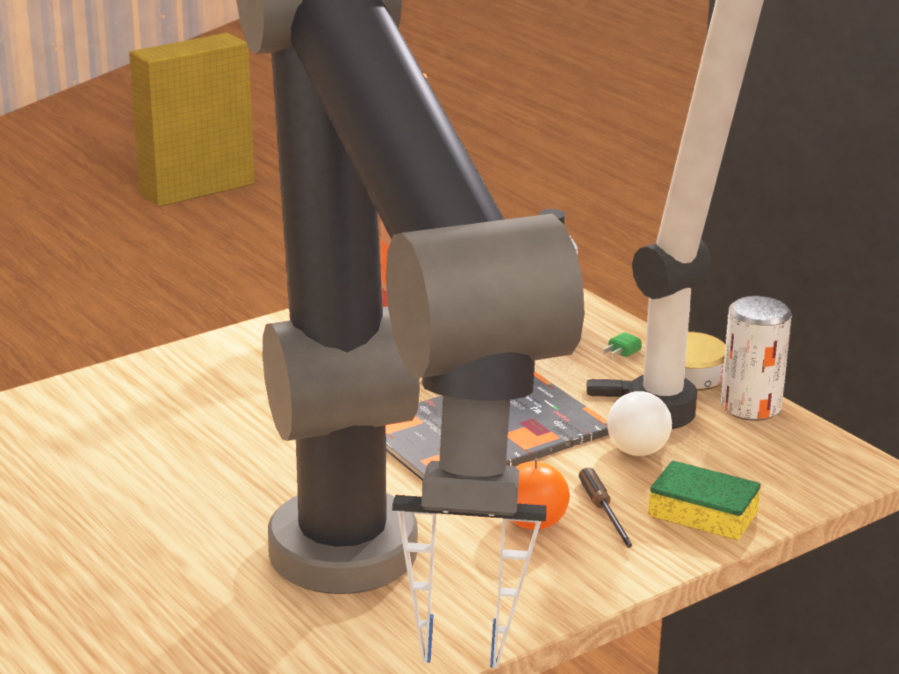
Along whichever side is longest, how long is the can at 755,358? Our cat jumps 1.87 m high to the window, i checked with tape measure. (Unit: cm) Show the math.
Depth ≈ 191.4 cm
Edge pixels: (748, 420), (761, 297)
Apparent size = √((761 − 748)² + (420 − 297)²) = 124 px
Focal length ≈ 1780 px
Real size = depth × apparent size ÷ focal length = 191.4 × 124 ÷ 1780 = 13.3 cm
